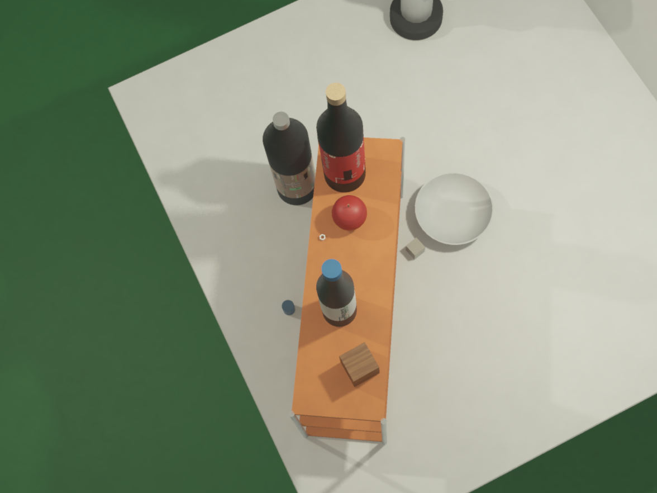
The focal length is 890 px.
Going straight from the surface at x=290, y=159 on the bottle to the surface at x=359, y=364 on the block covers 0.44 metres.
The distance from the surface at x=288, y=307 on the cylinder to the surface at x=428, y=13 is 0.73 metres.
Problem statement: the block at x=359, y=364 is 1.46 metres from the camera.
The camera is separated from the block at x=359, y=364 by 1.46 metres.
